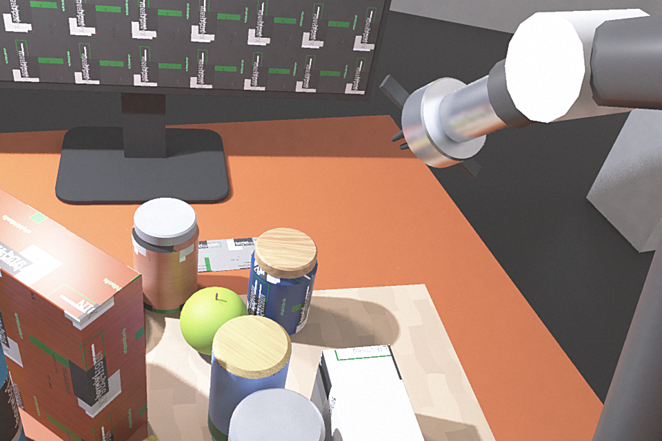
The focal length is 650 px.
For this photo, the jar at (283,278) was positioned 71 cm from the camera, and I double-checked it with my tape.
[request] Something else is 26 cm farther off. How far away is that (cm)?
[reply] Going by the figure you gave, it's 97 cm.
